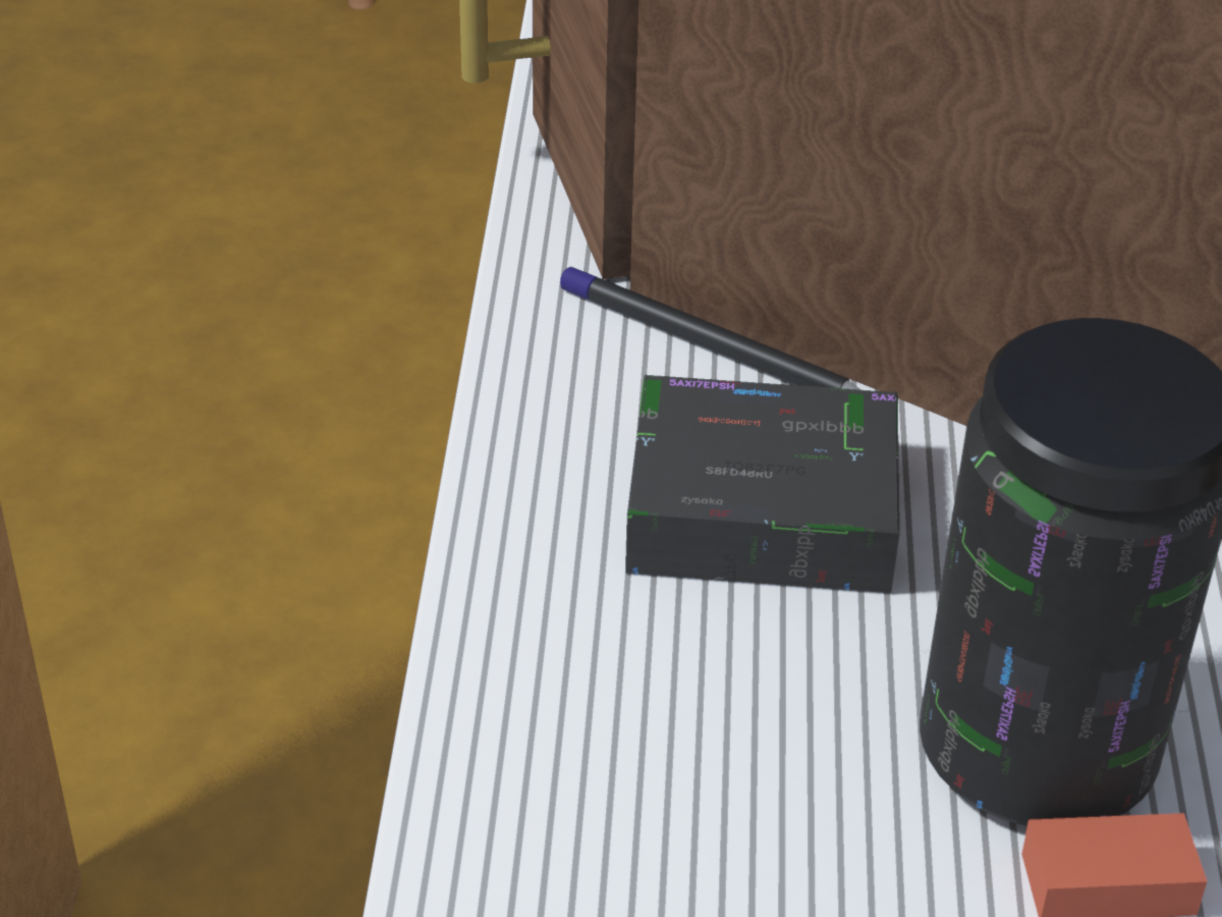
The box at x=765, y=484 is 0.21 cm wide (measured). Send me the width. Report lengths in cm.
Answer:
Roughly 8.7 cm. The 0.21 cm figure must have the wrong number or unit.
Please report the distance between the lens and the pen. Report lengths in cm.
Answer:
Around 83.1 cm.
